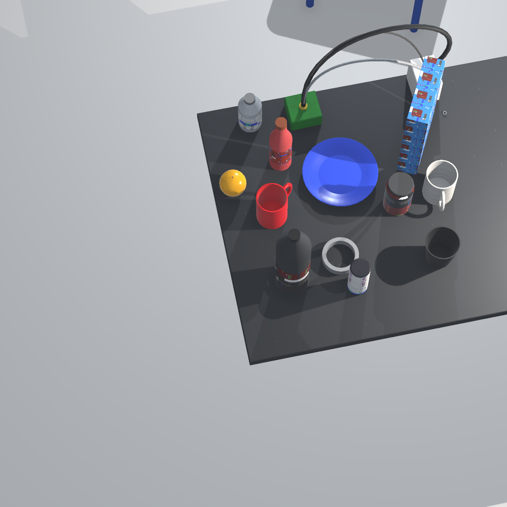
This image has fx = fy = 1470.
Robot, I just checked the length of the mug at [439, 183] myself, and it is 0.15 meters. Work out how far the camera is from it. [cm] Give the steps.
Real size = 15.0 cm (from the question)
Edges: (433, 204), (446, 160)
Apparent size = sqrt((446 - 433)^2 + (204 - 160)^2) = 46 px
Depth = focal length * real size / apparent size = 1470 * 15.0 / 46 = 479.3 cm
